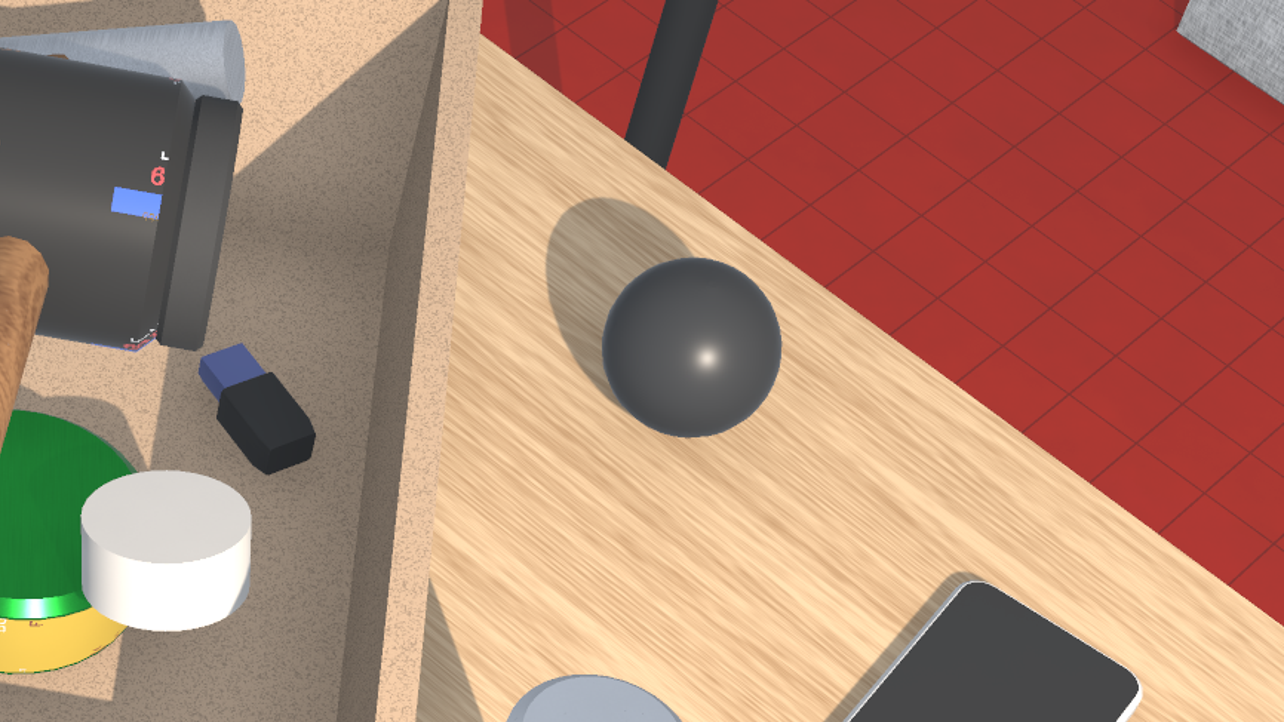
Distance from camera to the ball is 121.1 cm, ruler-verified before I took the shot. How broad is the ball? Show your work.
Depth = 121.1 cm, as given
Endpoints: (602, 347), (780, 347)
Size in pixels = 780 - 602 = 178 px
Focal length ~ 3670 px
Actual size = depth * size in pixels / focal length = 121.1 * 178 / 3670 = 5.9 cm
